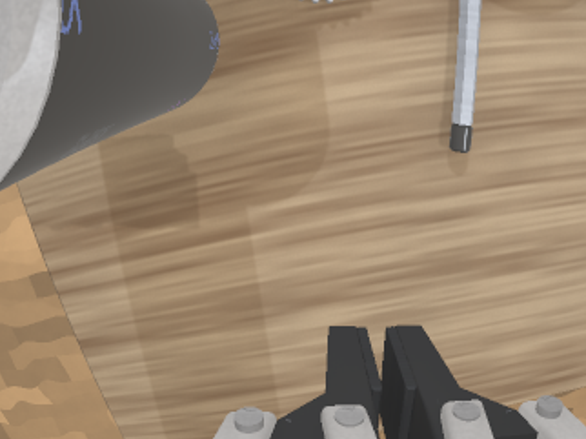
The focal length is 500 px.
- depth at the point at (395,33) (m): 0.17
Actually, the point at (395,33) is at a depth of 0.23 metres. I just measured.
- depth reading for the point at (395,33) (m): 0.23
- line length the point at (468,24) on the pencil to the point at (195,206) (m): 0.16
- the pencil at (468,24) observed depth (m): 0.22
